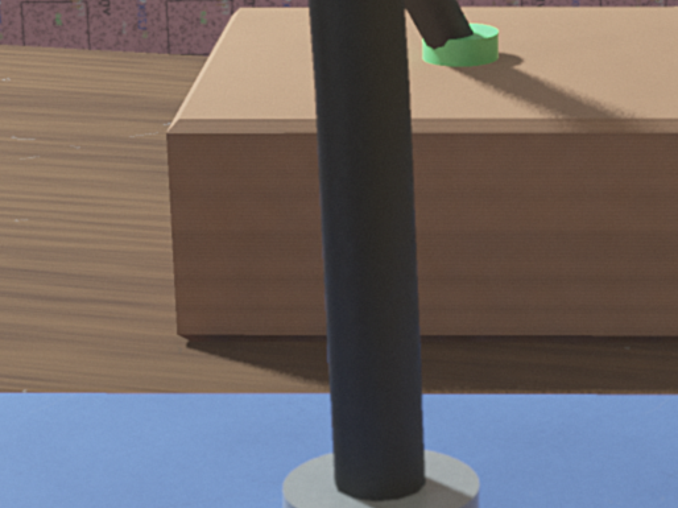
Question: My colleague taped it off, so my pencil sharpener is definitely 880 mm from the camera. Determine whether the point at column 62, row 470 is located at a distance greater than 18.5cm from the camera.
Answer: yes

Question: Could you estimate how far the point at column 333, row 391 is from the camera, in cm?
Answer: 23.4cm

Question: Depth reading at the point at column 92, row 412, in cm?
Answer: 27.2cm

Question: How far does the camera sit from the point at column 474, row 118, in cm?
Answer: 41.2cm

